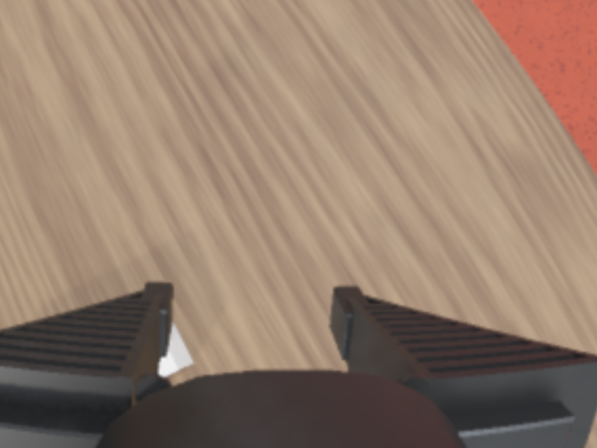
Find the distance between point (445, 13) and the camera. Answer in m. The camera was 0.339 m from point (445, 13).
0.339 m
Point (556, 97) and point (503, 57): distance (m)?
1.067 m
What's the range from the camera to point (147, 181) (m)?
0.328 m
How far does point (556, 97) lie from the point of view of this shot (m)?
1.28 m
